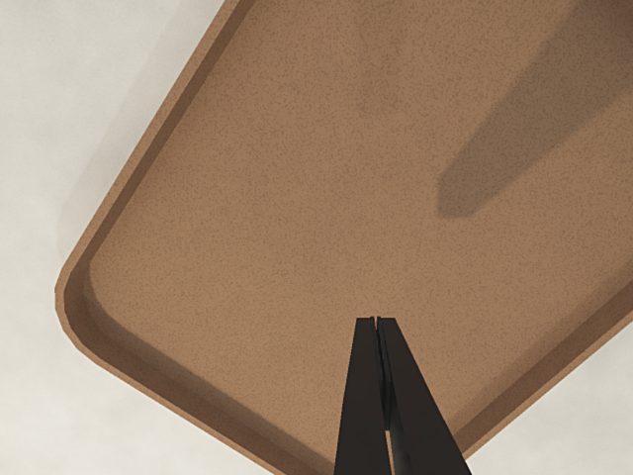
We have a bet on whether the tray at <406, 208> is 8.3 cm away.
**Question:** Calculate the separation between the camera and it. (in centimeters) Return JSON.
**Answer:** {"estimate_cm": 17.9}

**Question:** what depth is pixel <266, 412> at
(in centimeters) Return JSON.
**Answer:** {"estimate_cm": 22.2}

